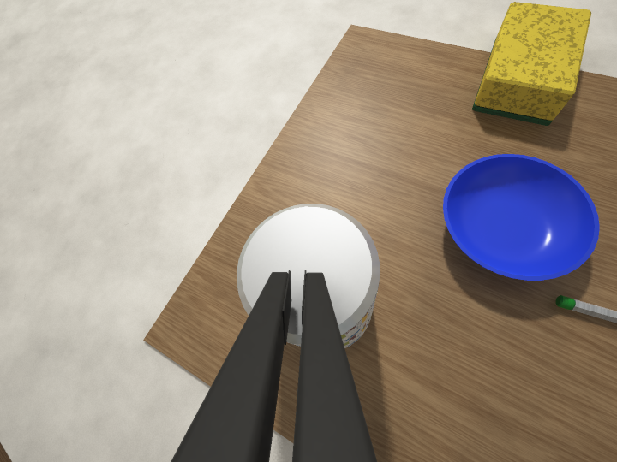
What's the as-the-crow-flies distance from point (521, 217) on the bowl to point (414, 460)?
199 mm
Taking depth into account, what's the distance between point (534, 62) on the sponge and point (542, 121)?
51 mm
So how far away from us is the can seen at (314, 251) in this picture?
159 mm
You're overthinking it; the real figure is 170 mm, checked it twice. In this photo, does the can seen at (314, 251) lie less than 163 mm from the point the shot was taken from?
nope
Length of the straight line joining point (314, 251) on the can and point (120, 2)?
610 mm
